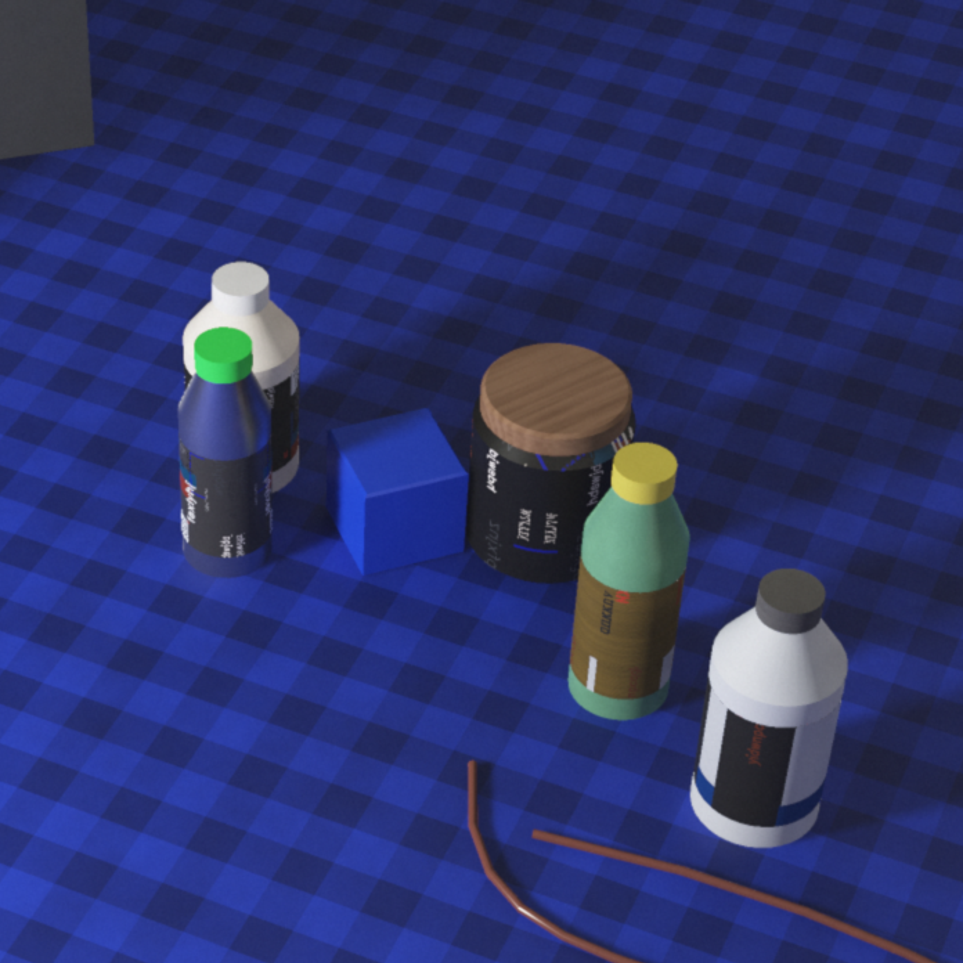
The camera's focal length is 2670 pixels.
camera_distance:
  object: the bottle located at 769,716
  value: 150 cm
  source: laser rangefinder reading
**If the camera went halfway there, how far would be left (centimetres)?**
75

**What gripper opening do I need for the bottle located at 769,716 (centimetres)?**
7

